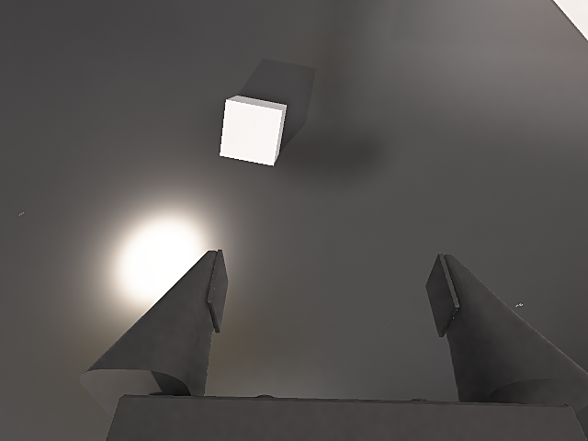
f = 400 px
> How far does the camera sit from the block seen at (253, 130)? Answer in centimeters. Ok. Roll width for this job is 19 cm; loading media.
21.2 cm
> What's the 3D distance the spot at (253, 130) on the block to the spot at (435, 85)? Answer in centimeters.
10.8 cm
